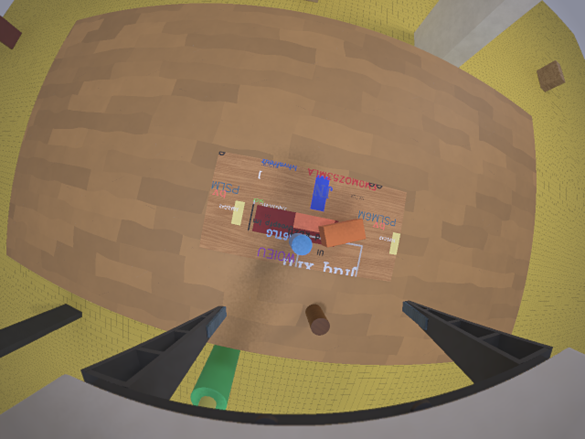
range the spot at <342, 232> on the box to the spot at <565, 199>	249.2cm.
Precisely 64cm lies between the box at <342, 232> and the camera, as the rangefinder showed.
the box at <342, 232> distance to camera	64cm.
